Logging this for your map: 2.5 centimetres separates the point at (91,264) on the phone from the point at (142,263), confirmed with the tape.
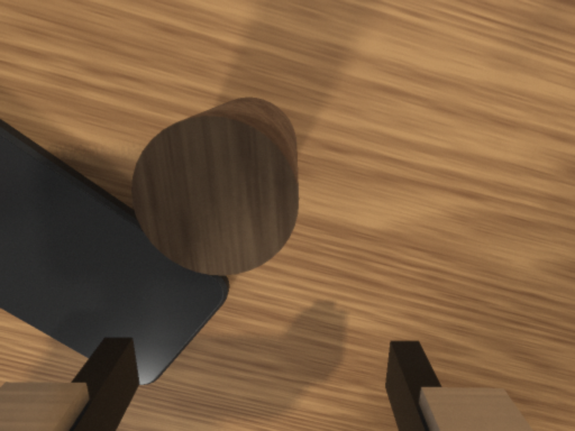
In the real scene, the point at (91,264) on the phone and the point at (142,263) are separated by 2.5 centimetres, point to point.
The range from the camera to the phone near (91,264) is 18.3 centimetres.
